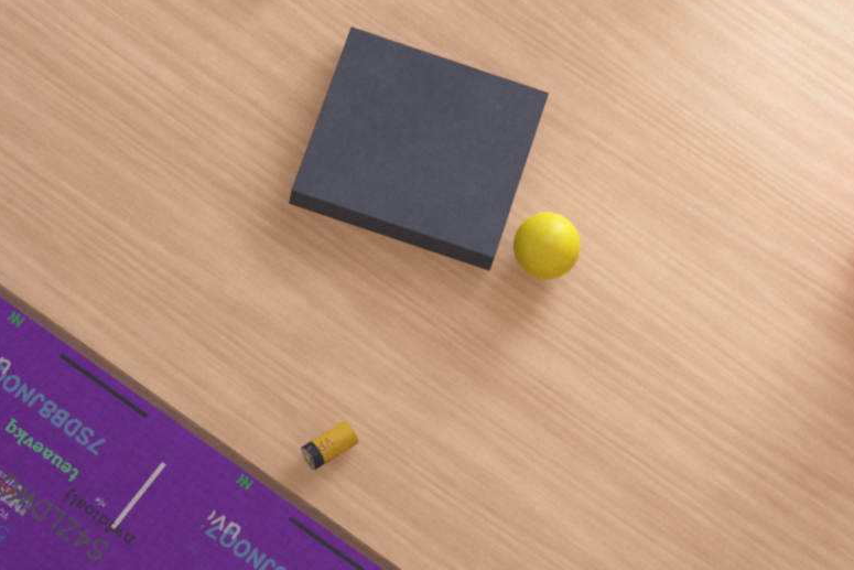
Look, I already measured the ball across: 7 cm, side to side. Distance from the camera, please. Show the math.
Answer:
Actual size: about 7.0 cm (your figure)
Opposite edges: (514, 246), (580, 246)
Size in the image = 580 - 514 = 66 px
Focal length: about 3270 px
Distance from the camera = focal length * actual size / size in the image = 3270 * 7.0 / 66 = 346.8 cm
